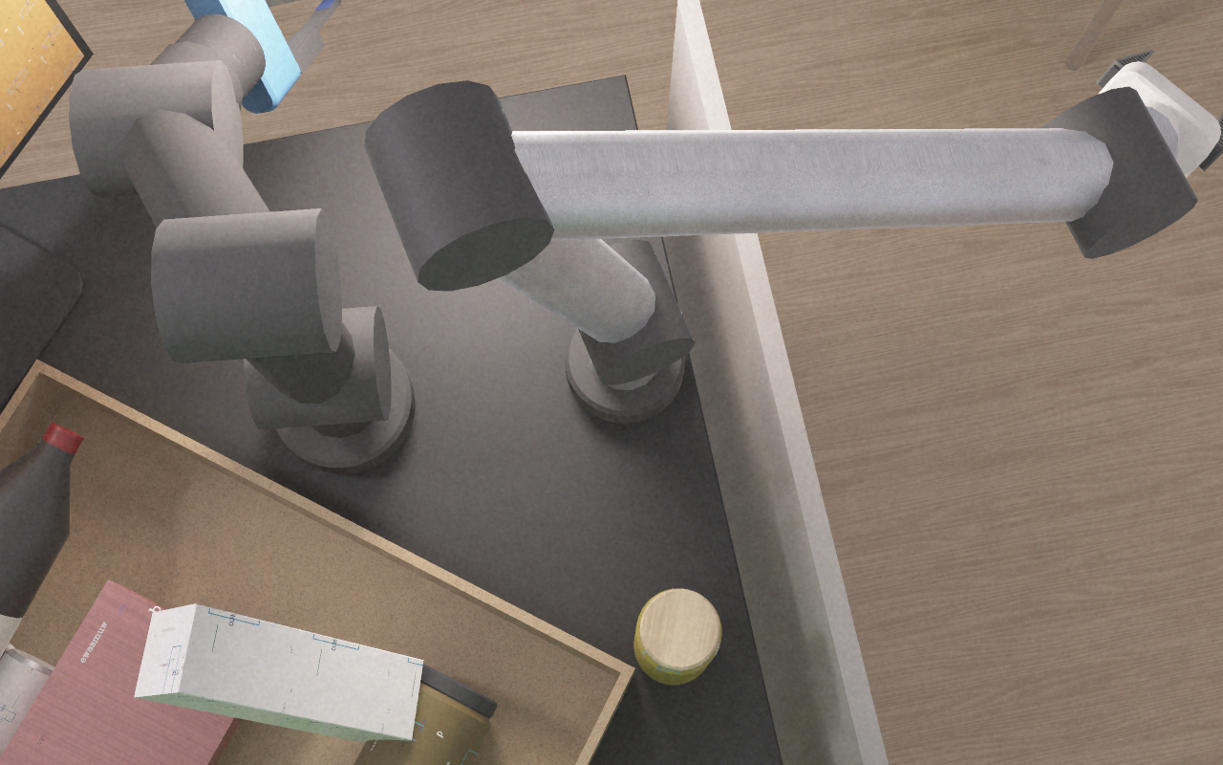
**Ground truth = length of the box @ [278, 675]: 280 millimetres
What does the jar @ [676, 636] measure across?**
86 millimetres

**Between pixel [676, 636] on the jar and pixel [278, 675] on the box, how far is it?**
399 millimetres

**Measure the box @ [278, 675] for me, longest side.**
280 millimetres

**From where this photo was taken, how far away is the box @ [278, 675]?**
1396 millimetres

